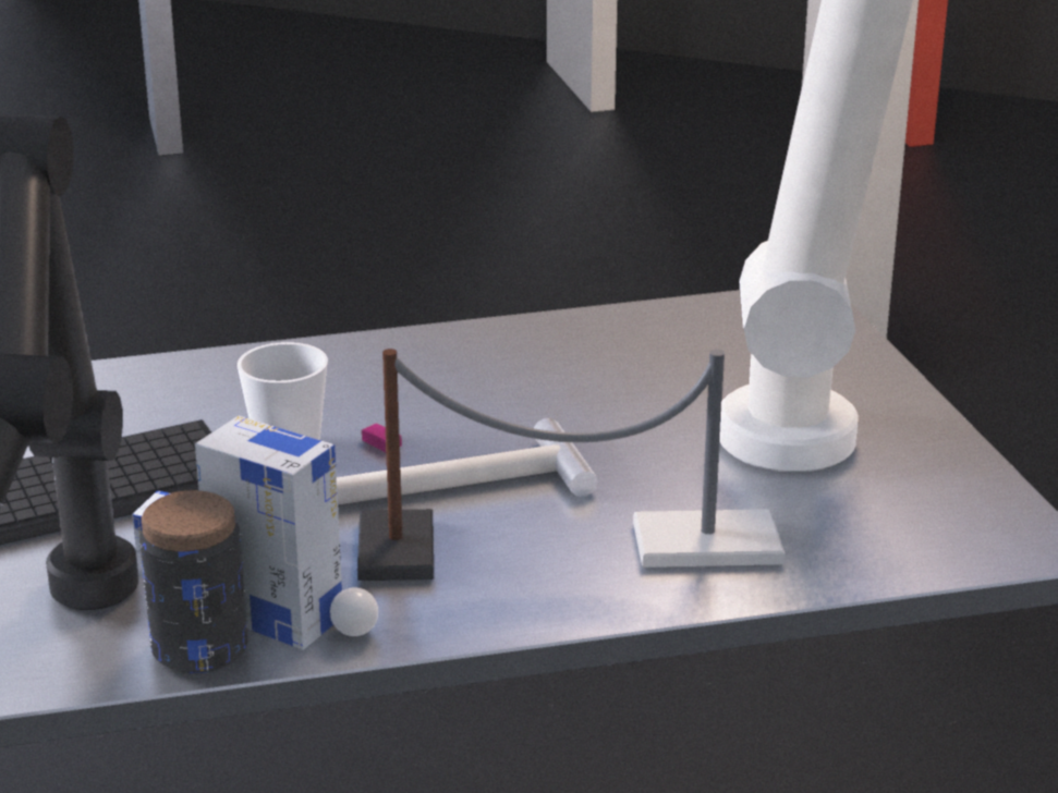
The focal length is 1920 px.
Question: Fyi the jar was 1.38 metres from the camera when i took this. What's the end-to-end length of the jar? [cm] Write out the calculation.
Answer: Depth ≈ 138.0 cm (from the question)
Edges: (185, 492), (203, 673)
Span in the image = √((203 − 185)² + (673 − 492)²) = 182 px
Real span = depth × span in the image ÷ focal length = 138.0 × 182 ÷ 1920 = 13.1 cm
